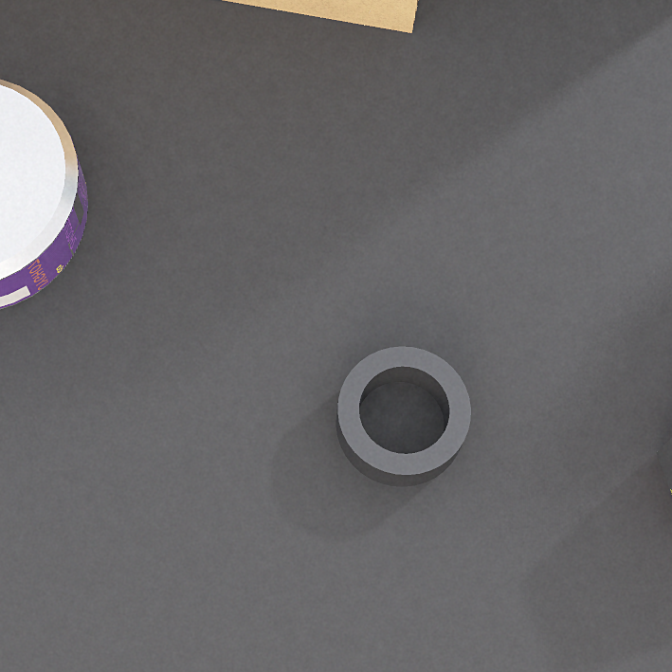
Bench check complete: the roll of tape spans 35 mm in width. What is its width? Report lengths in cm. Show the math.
True size: about 3.5 cm (given)
So the width is 3.5 cm.
